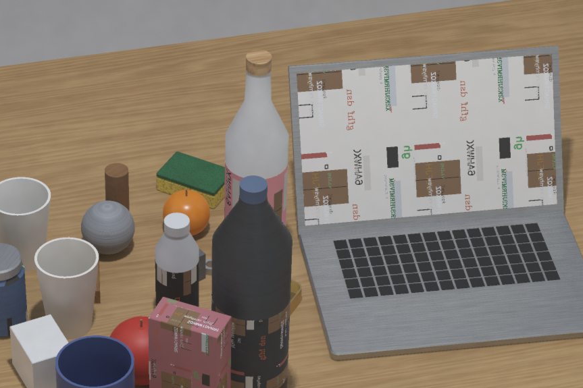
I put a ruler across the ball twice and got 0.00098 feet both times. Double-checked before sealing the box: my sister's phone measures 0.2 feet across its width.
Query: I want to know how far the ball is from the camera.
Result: 8.8 feet
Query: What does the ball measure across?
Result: That 0.00098 feet doesn't fit this picture. I'd estimate 0.2 feet.
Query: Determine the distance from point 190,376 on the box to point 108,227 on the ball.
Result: 1.2 feet
